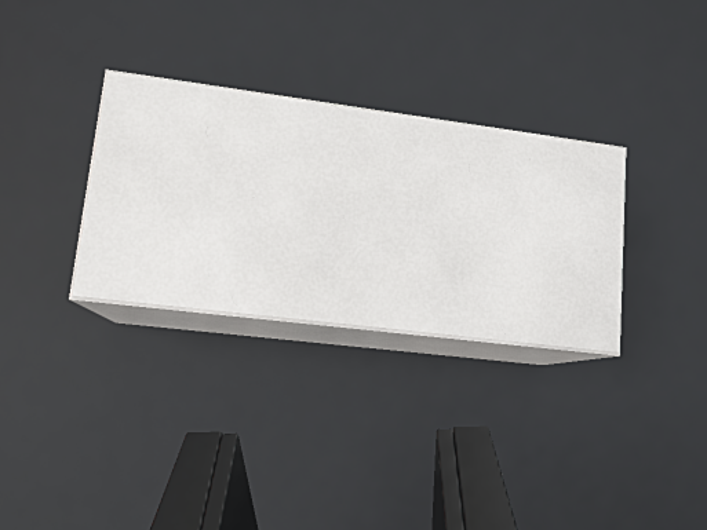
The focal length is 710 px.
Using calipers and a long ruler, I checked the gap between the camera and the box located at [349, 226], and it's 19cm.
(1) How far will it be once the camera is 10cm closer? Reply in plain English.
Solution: That would be 9cm.
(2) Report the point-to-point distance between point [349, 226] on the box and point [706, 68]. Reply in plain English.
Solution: It comes to 18.1cm.
